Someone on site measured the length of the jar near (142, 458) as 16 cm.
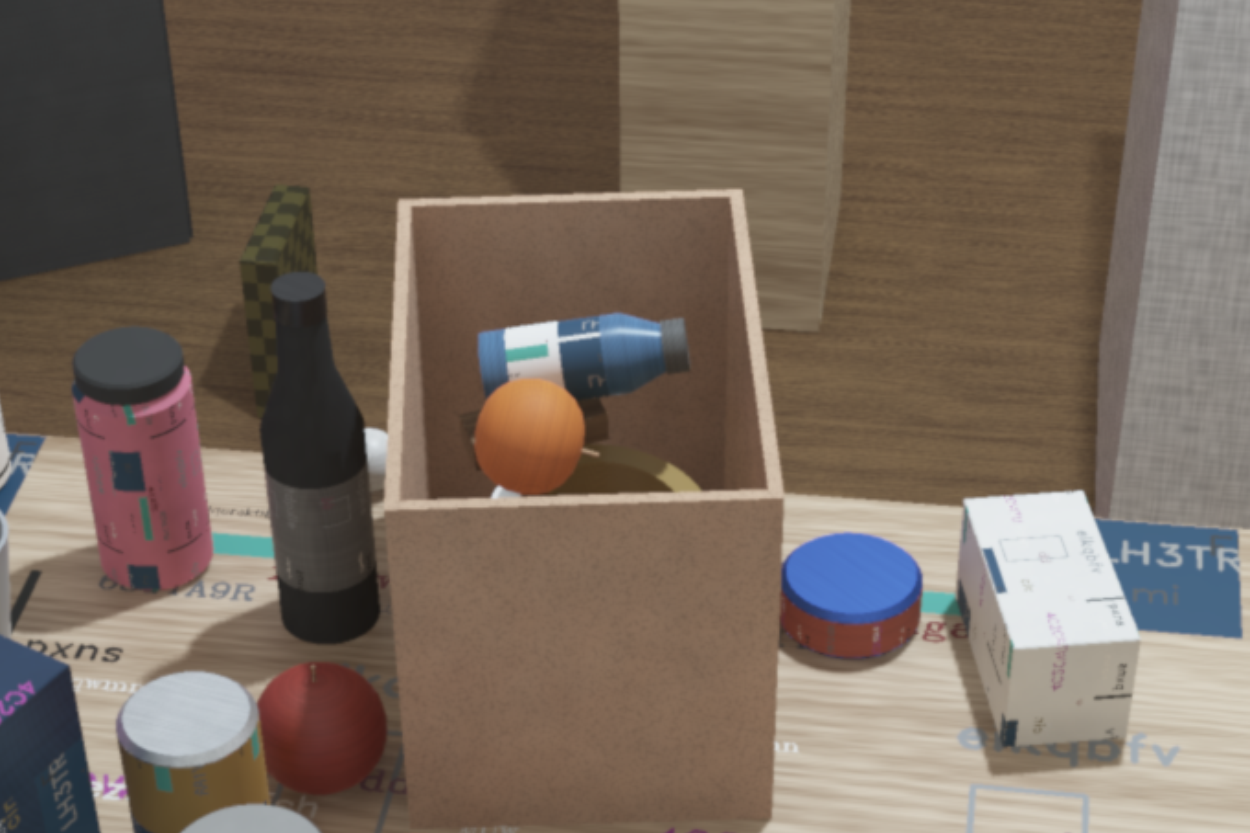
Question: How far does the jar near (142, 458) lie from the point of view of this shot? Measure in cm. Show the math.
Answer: Actual size ≈ 16.0 cm, as given
Edge pixels: (121, 327), (165, 588)
Apparent size = √((165 − 121)² + (588 − 327)²) = 265 px
Focal length ≈ 2740 px
Depth = focal length × actual size / apparent size = 2740 × 16.0 / 265 = 165.4 cm
